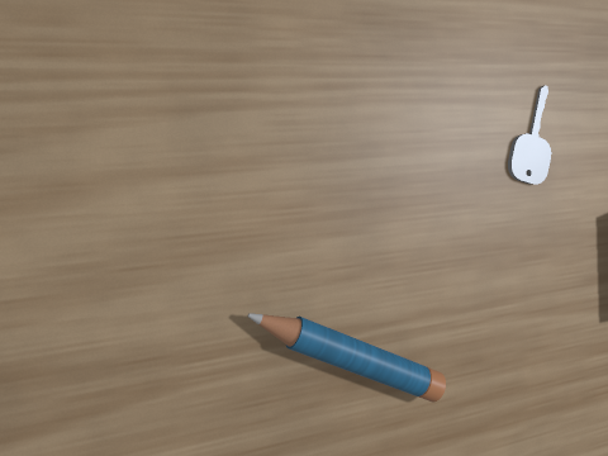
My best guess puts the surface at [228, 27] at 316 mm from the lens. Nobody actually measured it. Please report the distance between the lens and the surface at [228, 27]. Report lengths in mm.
247 mm
